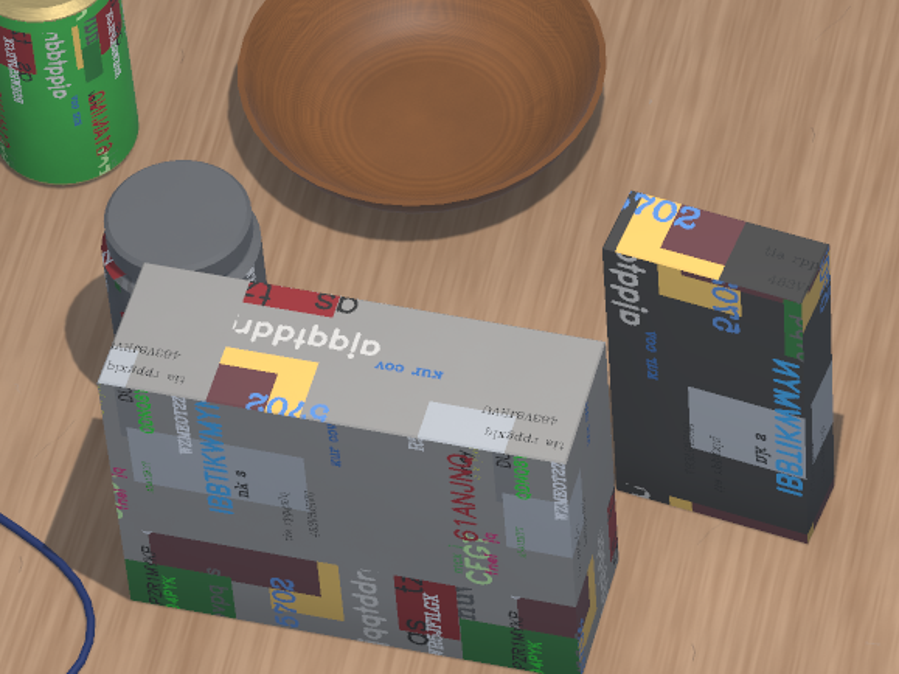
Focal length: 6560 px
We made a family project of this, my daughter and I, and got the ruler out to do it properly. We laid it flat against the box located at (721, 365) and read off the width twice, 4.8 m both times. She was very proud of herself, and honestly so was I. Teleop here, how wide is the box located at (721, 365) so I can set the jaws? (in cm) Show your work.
4.8 m can't be right, so I'll go by the picture.
Depth: about 283.6 cm
Edge pixels: (609, 369), (831, 365)
Size in pixels = sqrt((831 - 609)^2 + (369 - 365)^2) = 222 px
True size = depth * size in pixels / focal length = 283.6 * 222 / 6560 = 9.6 cm
